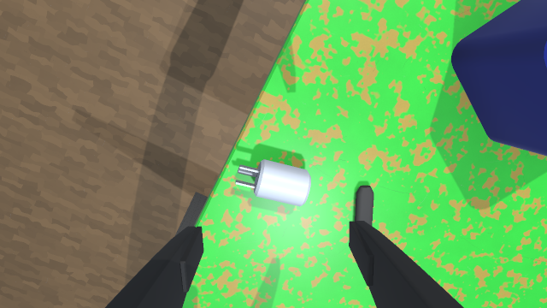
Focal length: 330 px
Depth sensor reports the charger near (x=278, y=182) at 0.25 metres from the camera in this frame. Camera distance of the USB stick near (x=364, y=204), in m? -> 0.284 metres
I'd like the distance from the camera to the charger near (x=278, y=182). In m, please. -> 0.25 metres
